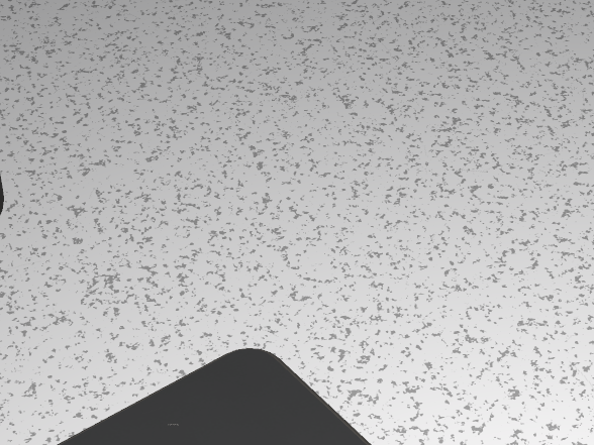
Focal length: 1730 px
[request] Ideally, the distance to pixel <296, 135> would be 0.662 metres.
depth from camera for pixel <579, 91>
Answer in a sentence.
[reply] Pixel <579, 91> has a depth from the camera of 0.581 metres.
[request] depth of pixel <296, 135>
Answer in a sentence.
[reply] Pixel <296, 135> is at a depth of 0.564 metres.
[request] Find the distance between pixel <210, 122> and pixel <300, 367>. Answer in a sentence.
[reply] Between pixel <210, 122> and pixel <300, 367>, the distance is 0.116 metres.
